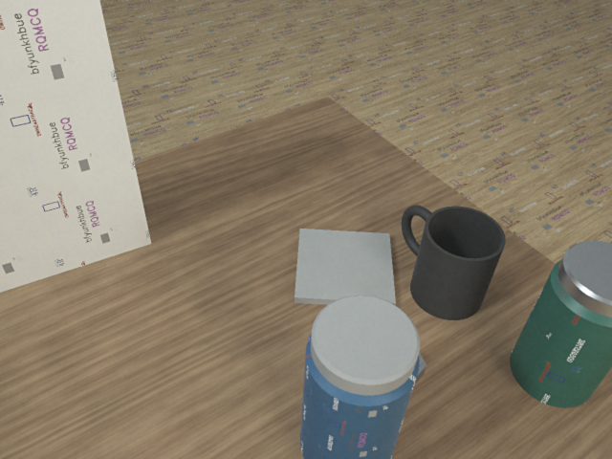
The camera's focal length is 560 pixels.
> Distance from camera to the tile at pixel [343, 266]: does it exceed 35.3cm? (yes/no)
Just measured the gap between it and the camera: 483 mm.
Yes
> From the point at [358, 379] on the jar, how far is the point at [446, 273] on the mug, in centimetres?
17.4cm
